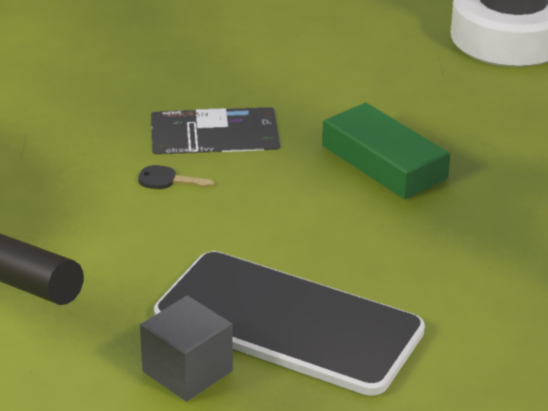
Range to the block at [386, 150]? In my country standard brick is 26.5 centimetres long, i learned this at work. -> Approximately 96.9 centimetres.
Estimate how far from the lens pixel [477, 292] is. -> Approximately 88.5 centimetres.
